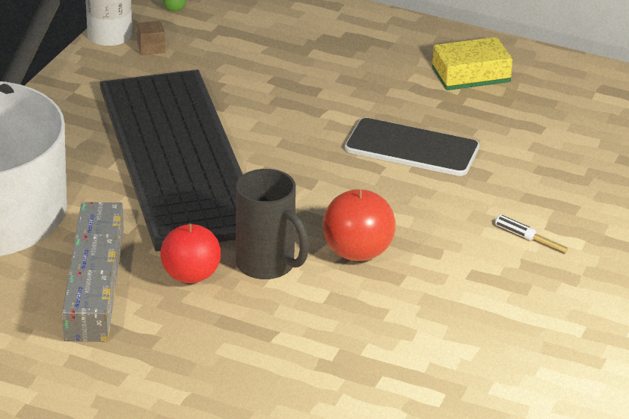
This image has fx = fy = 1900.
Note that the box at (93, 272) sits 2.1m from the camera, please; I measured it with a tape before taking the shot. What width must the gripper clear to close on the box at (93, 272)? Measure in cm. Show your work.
Depth ~ 210.0 cm (given)
Opposite edges: (69, 268), (117, 275)
Size in the image = sqrt((117 - 69)**2 + (275 - 268)**2) = 49 px
Real size = depth * size in the image / focal length = 210.0 * 49 / 1900 = 5.4 cm
